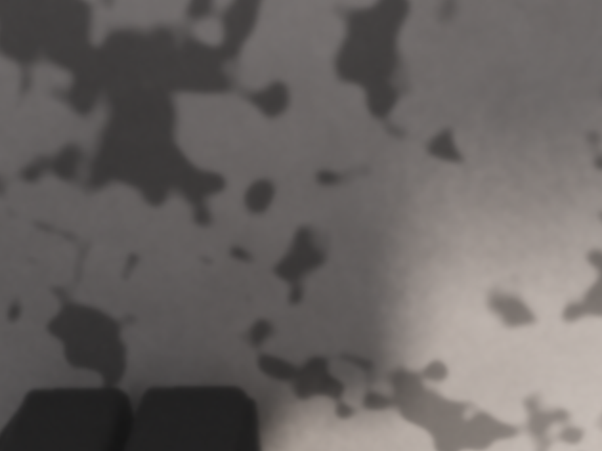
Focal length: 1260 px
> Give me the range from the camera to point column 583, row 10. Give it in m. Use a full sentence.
The camera sees point column 583, row 10 at a depth of 0.085 metres.
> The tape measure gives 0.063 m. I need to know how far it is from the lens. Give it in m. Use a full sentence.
The camera sees point column 583, row 10 at a depth of 0.063 metres.
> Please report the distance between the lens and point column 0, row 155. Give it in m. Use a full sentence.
In camera coordinates, point column 0, row 155 has a depth of 0.07 metres.
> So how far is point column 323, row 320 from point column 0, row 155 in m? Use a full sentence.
A string stretched from point column 323, row 320 to point column 0, row 155 would measure 0.02 metres.
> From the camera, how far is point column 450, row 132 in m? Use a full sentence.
Measured from the camera, point column 450, row 132 is 0.067 metres away.
